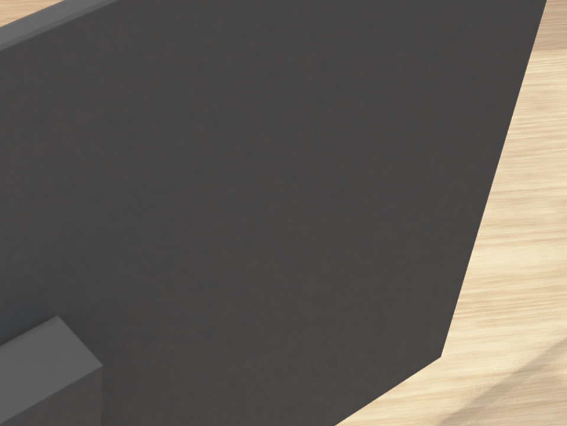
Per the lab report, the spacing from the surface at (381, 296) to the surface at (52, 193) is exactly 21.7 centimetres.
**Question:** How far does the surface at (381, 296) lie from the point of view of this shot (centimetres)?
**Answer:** 61.9

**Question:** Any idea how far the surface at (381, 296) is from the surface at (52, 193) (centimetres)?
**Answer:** 21.7

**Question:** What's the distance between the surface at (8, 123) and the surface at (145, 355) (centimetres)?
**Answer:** 14.3

